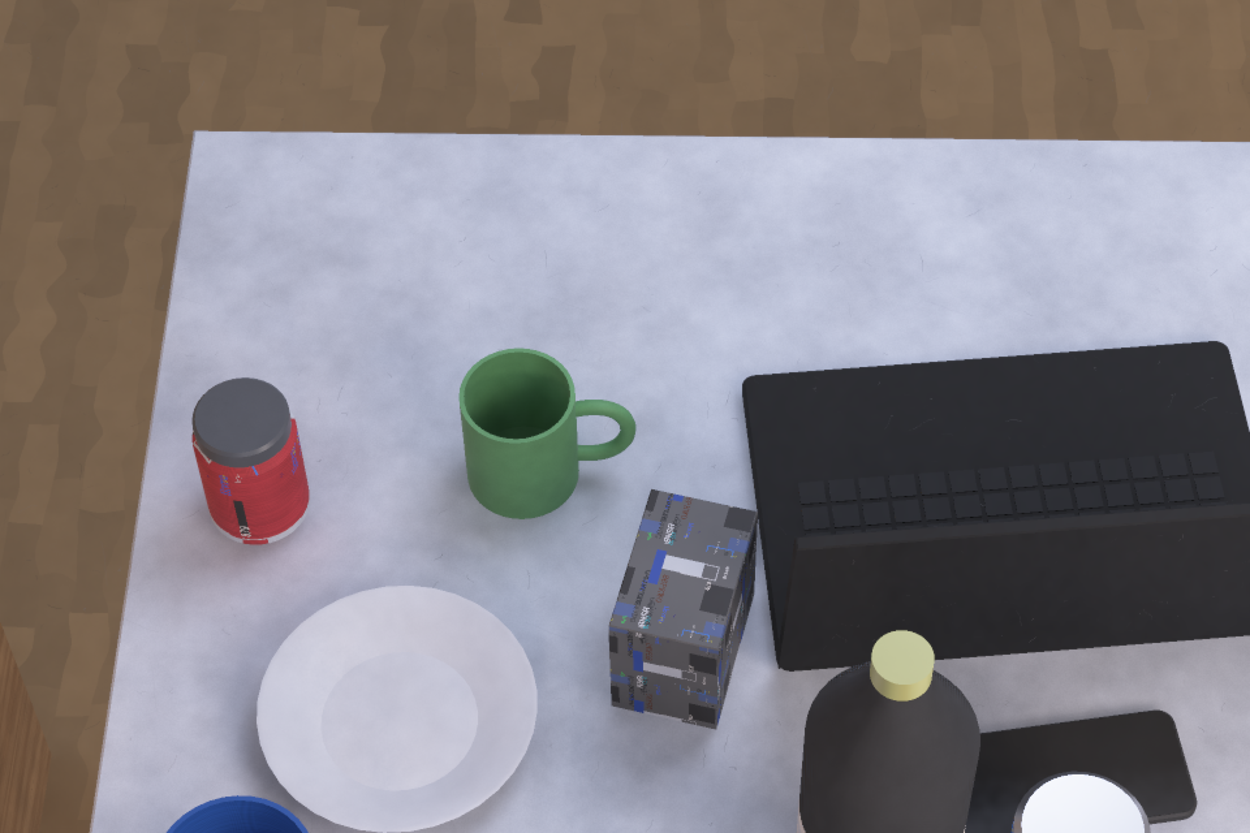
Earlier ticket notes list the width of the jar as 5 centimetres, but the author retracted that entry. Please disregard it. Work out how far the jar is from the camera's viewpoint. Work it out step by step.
True size: about 6.2 cm
Edges: (199, 471), (301, 450)
Size in the image = sqrt((301 - 199)^2 + (471 - 450)^2) = 104 px
Focal length: about 2810 px
Depth = focal length * true size / size in the image = 2810 * 6.2 / 104 = 167.5 cm
